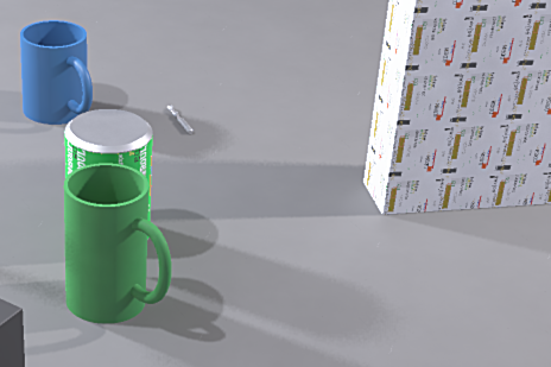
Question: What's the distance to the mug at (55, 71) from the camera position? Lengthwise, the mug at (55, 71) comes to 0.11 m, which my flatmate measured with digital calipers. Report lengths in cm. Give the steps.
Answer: Real size = 11.0 cm (as stated)
Edges: (54, 20), (58, 123)
Size in pixels = sqrt((58 - 54)^2 + (123 - 20)^2) = 103 px
Focal length ≈ 1260 px
Distance = focal length * real size / size in pixels = 1260 * 11.0 / 103 = 134.6 cm
